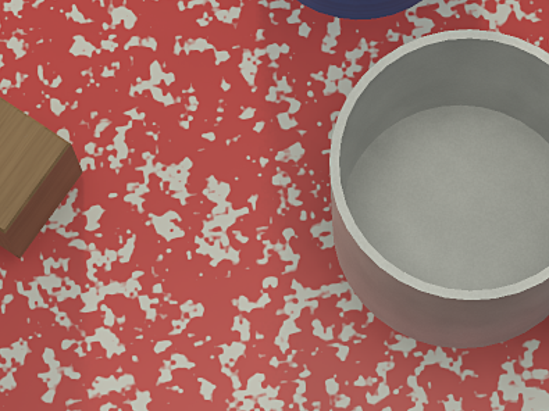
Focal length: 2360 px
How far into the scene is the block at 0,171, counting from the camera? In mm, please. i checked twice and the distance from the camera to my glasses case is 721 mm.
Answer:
Around 783 mm.
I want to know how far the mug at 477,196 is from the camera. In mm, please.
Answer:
Maybe 809 mm.
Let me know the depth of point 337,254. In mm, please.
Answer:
It's roughly 809 mm from the lens.
